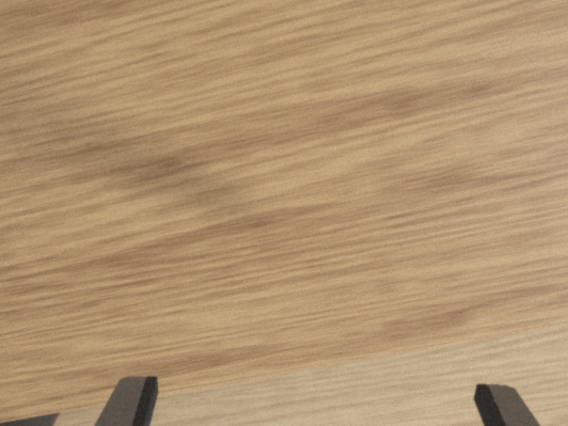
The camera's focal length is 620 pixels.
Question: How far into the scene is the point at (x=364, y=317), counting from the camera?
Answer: 18.2 centimetres.

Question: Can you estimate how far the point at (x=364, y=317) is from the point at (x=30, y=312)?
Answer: 10 centimetres.

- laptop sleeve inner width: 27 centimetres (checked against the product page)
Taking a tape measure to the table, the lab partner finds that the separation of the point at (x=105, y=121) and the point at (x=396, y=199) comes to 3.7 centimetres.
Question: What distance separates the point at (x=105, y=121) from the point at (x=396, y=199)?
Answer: 3.7 centimetres.

